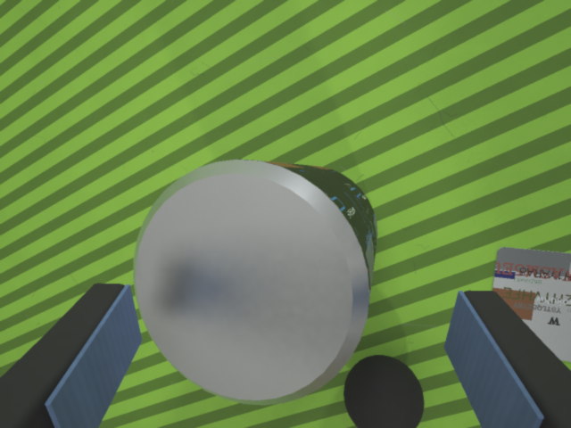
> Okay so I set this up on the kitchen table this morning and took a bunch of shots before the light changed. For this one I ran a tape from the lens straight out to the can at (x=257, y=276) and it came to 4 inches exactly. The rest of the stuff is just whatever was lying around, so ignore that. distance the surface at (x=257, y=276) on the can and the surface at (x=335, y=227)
1 inch.
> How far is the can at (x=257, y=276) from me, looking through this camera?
4 inches.
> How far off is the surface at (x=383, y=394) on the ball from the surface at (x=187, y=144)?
7 inches.
